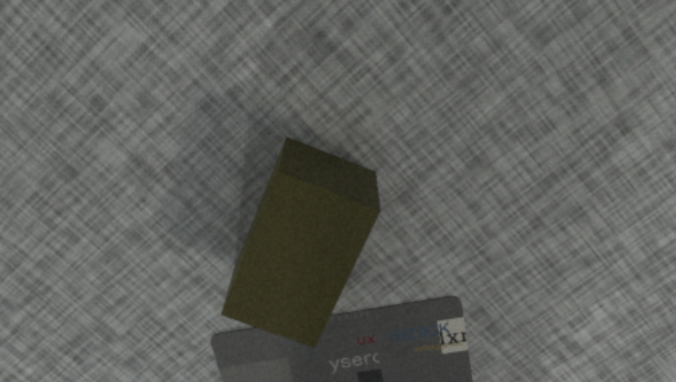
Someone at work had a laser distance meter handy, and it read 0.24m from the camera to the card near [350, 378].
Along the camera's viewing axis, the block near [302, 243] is 0.191m out.
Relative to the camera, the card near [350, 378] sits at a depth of 0.24m.
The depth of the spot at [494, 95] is 0.206m.
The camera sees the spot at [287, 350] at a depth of 0.236m.
